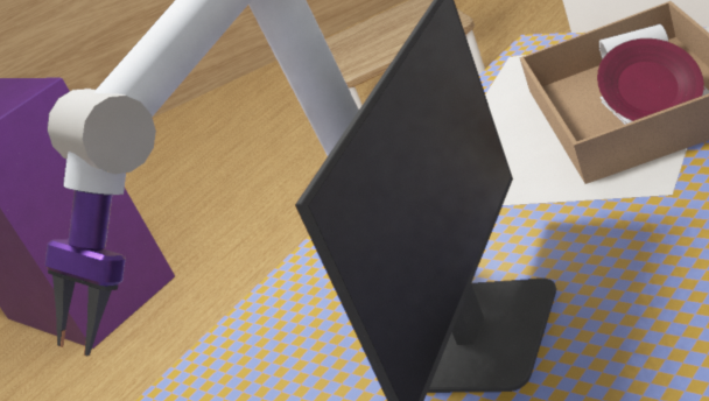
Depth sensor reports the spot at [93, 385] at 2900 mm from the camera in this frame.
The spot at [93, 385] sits 2900 mm from the camera.
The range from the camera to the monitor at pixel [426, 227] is 1233 mm.
